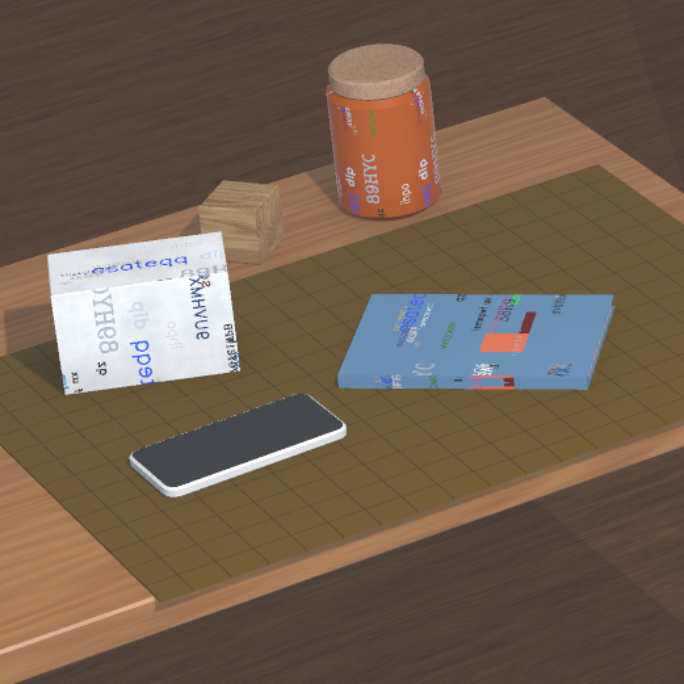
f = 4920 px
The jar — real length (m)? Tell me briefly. Along its longest axis, the jar measures 0.13 m.
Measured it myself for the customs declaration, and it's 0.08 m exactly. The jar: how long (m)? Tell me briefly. Along its longest axis, the jar measures 0.08 m.
